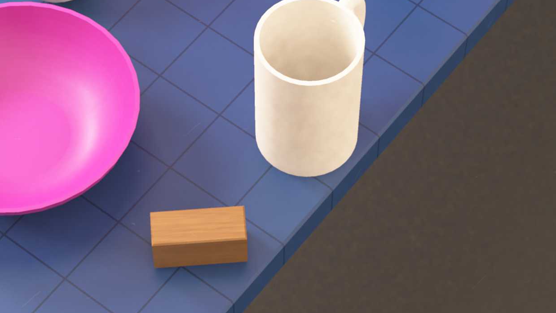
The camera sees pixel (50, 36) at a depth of 117.8 cm.
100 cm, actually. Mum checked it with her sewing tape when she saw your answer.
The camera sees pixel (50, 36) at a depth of 100 cm.
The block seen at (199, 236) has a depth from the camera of 92.3 cm.
